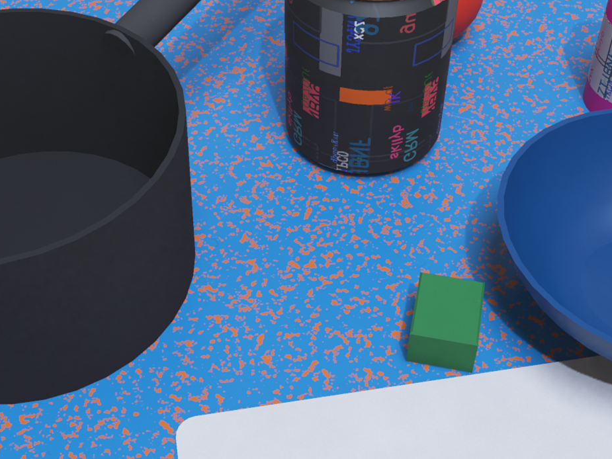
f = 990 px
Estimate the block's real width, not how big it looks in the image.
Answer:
1.2 inches.
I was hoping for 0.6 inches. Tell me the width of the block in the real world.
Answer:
1.2 inches.
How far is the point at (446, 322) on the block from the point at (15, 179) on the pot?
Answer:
9.7 inches.
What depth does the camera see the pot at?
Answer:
21.1 inches.
